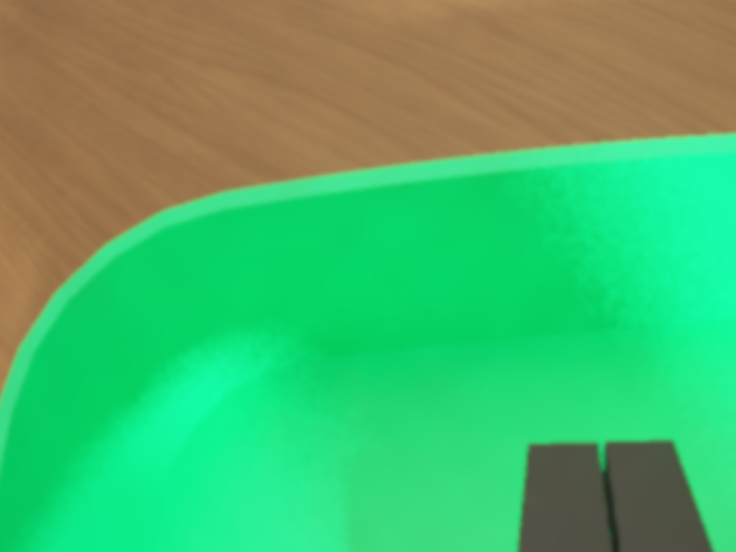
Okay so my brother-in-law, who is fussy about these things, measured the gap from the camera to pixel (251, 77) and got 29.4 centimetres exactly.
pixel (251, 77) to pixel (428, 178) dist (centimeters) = 16.2
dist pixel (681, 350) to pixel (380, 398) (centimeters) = 7.6
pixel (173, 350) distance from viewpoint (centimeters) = 19
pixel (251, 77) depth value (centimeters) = 29.4
